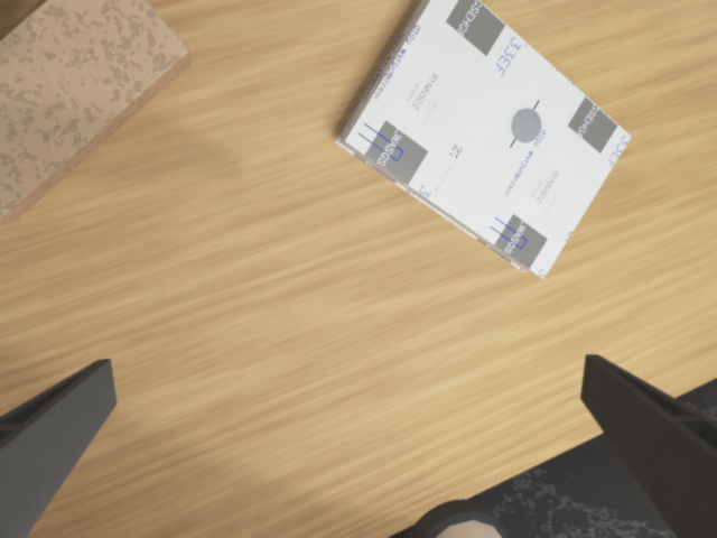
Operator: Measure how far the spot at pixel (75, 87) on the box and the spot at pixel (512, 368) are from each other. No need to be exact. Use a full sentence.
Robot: The distance from the spot at pixel (75, 87) on the box to the spot at pixel (512, 368) is 36 centimetres.
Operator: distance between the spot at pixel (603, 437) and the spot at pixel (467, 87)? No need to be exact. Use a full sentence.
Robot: In the real scene, the spot at pixel (603, 437) and the spot at pixel (467, 87) are separated by 66 centimetres, point to point.
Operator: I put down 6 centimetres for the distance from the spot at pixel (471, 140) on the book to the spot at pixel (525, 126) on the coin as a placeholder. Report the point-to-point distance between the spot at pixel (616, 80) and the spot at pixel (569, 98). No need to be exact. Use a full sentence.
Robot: A straight line from the spot at pixel (616, 80) to the spot at pixel (569, 98) would be 7 centimetres long.
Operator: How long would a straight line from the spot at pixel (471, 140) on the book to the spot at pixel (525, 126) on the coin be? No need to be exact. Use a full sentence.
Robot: A string stretched from the spot at pixel (471, 140) on the book to the spot at pixel (525, 126) on the coin would measure 4 centimetres.
